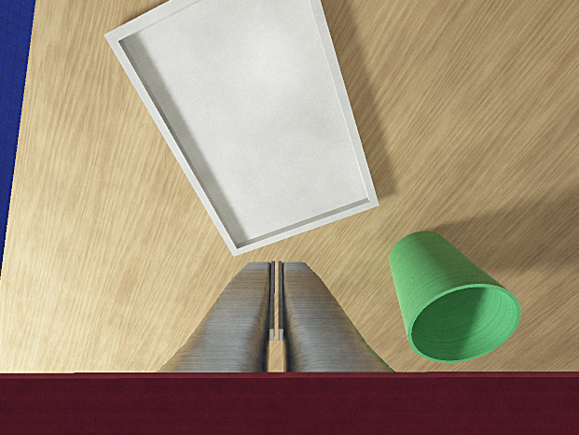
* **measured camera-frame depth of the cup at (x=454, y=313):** 32.3 centimeters
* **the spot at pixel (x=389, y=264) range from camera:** 36.2 centimeters
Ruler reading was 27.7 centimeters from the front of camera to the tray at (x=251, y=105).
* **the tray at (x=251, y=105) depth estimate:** 27.7 centimeters
